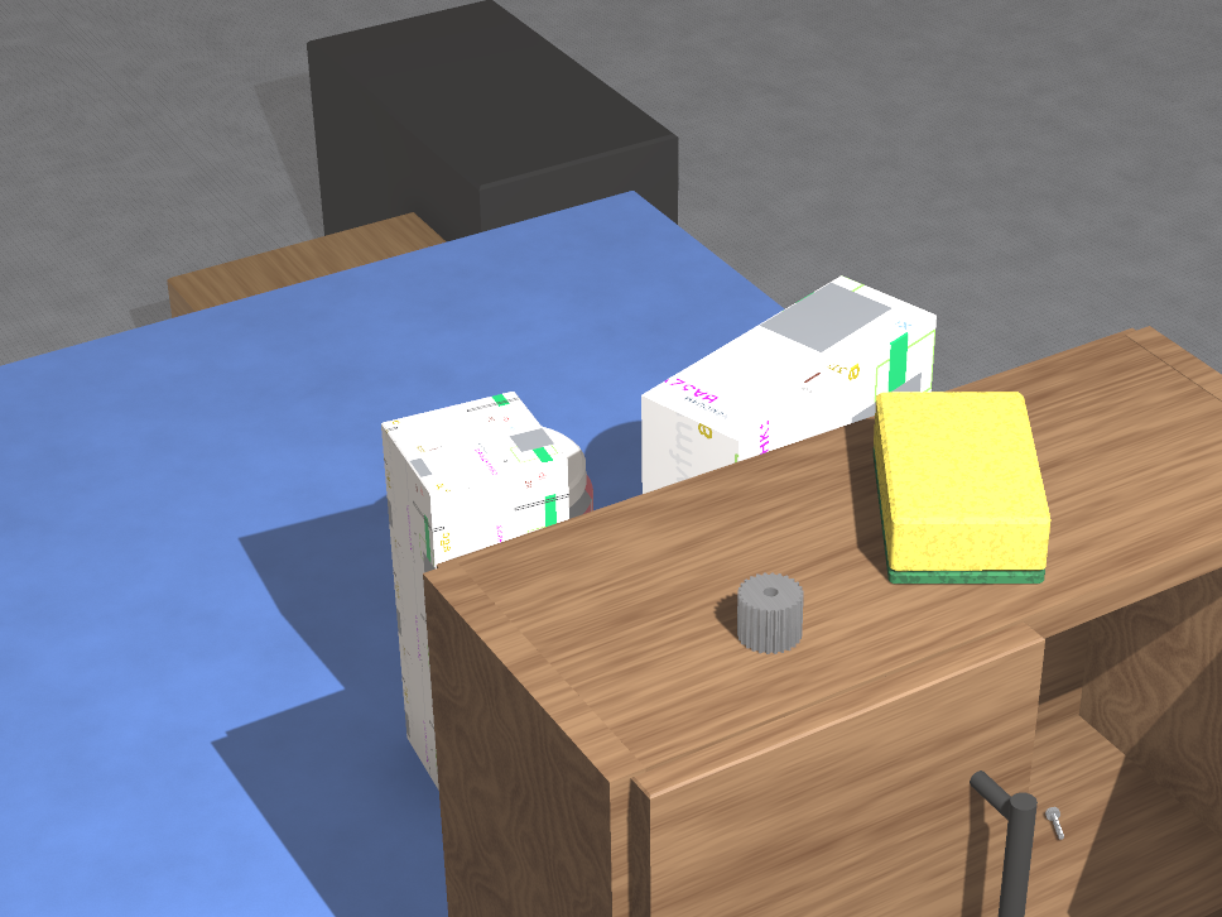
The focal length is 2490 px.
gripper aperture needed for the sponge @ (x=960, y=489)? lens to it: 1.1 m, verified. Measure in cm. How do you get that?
Distance ≈ 110.0 cm (as stated)
Edge pixels: (877, 488), (1043, 488)
Span in pixels = 1043 - 877 = 166 px
Physical span = distance · span in pixels / focal length = 110.0 · 166 / 2490 = 7.3 cm
